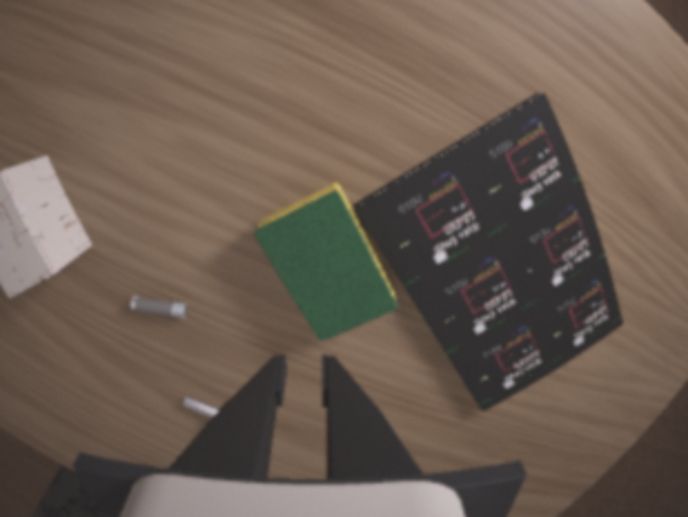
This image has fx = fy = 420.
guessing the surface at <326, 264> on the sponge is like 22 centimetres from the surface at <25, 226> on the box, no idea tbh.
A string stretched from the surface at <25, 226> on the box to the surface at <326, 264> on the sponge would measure 20 centimetres.
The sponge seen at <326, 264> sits 26 centimetres from the camera.
